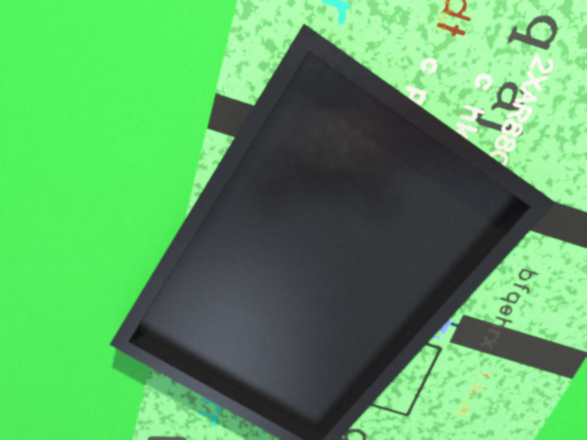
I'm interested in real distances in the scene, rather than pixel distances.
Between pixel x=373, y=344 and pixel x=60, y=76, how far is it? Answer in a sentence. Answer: Measured point to point, pixel x=60, y=76 and pixel x=373, y=344 are 19.5 cm apart.
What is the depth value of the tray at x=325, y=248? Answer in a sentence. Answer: The distance from the camera to the tray at x=325, y=248 is 21.3 cm.
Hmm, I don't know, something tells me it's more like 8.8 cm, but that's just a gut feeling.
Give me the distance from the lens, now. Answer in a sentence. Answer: The camera is separated from the tray at x=325, y=248 by 21.3 cm.
